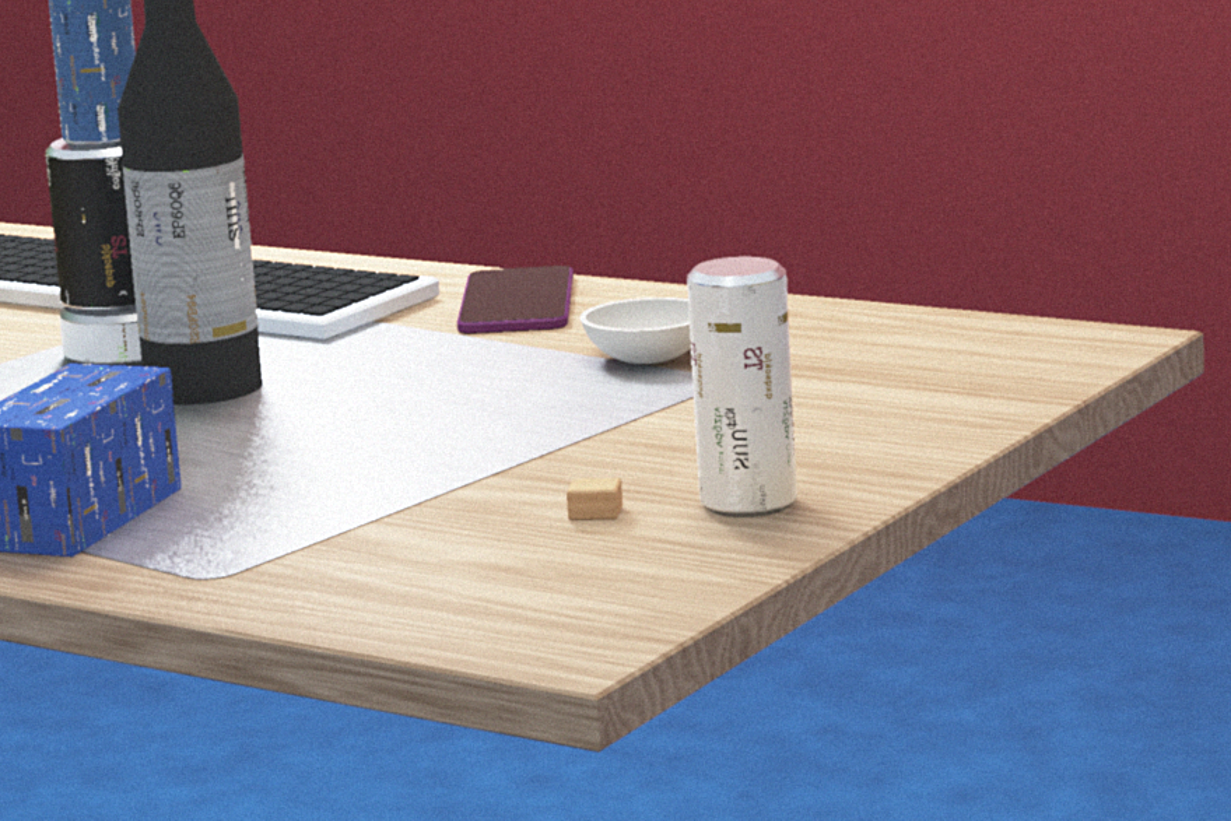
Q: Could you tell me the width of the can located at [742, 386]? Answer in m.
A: 0.05
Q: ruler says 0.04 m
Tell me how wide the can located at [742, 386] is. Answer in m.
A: 0.04
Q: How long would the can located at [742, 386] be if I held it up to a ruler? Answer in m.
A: 0.11
